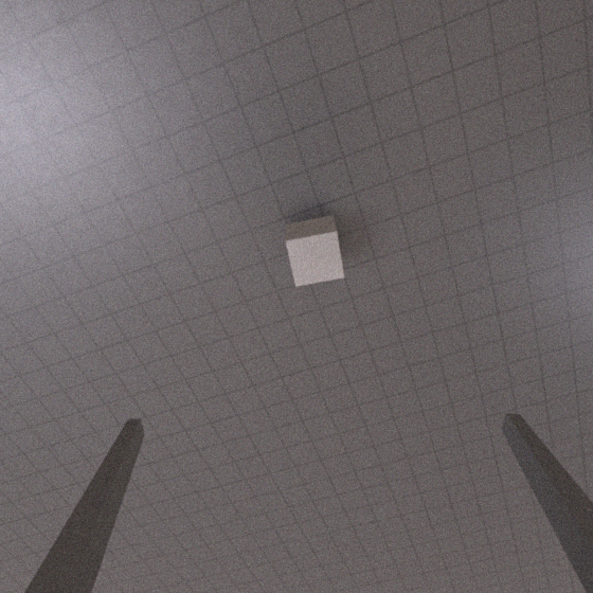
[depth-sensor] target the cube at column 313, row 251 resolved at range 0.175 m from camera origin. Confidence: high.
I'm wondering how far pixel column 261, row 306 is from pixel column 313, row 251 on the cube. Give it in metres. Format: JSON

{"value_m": 0.046}

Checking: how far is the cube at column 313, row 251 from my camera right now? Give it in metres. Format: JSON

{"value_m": 0.175}

